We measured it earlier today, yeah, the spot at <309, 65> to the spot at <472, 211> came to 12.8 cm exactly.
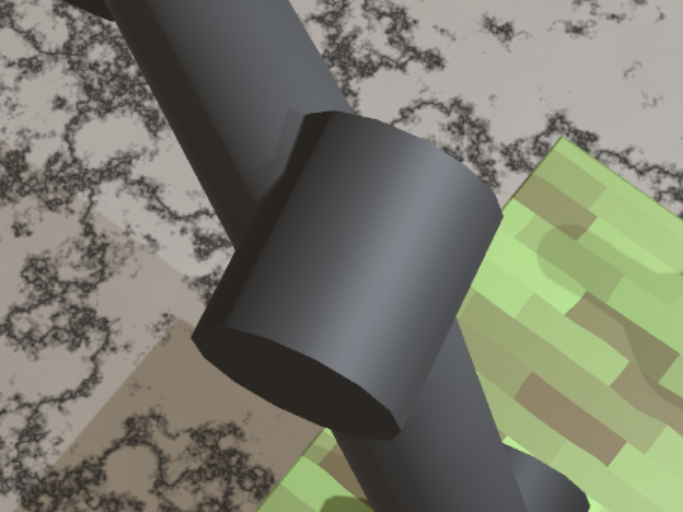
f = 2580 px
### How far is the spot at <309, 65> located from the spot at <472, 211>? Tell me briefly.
It comes to 12.8 cm.

